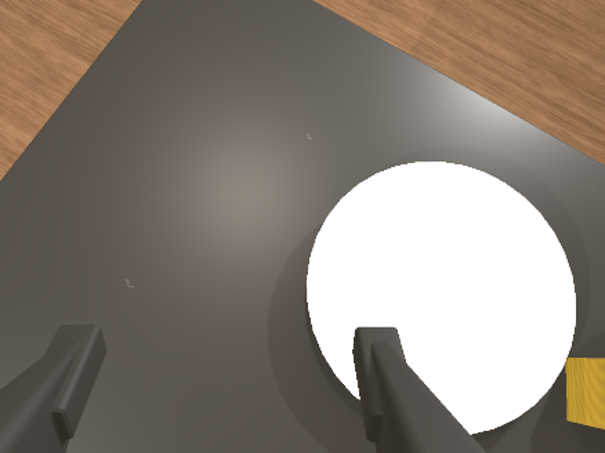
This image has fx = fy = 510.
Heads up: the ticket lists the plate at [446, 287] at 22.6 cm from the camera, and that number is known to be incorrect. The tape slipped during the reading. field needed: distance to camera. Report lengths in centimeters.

29.9 cm

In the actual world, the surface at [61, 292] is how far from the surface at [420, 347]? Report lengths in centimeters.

20.5 cm

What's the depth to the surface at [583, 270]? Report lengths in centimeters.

31.5 cm

